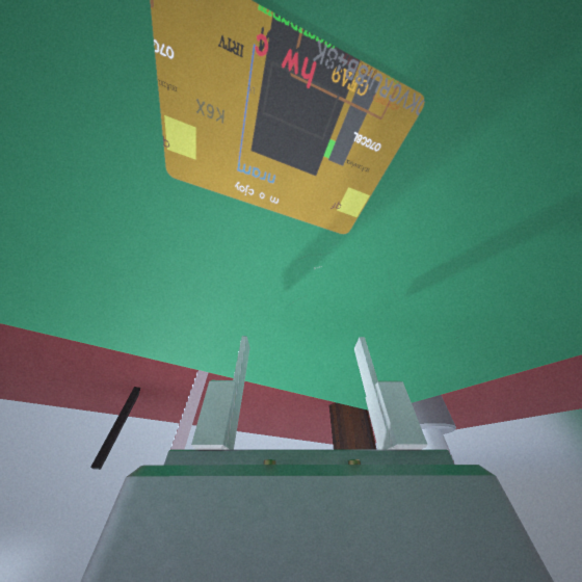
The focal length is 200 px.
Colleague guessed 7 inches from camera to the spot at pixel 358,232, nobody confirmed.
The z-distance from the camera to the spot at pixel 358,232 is 4 inches.
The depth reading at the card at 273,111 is 3 inches.
